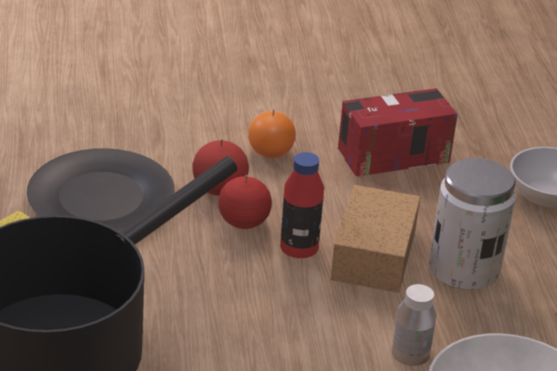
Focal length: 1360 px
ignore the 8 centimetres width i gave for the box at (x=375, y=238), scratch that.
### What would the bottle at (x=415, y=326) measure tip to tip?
9 centimetres

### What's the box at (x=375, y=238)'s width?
9 centimetres

